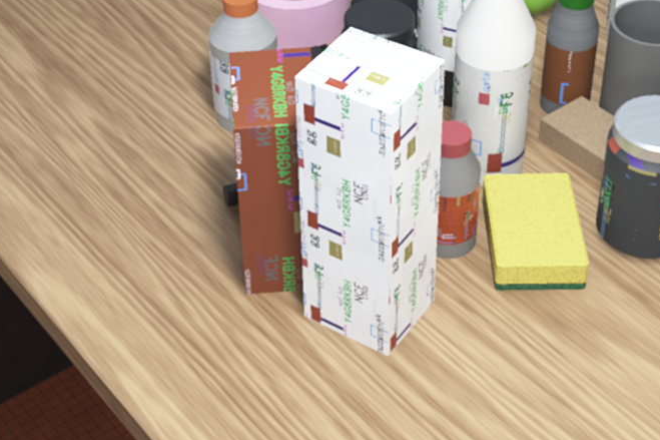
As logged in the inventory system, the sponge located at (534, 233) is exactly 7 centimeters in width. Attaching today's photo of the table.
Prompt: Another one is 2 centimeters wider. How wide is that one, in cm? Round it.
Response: It works out to 9 centimeters.

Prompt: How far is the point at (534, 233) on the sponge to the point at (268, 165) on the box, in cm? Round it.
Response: The point at (534, 233) on the sponge and the point at (268, 165) on the box are 22 centimeters apart.

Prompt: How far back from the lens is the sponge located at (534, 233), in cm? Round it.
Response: Measured from the camera, the sponge located at (534, 233) is 103 centimeters away.

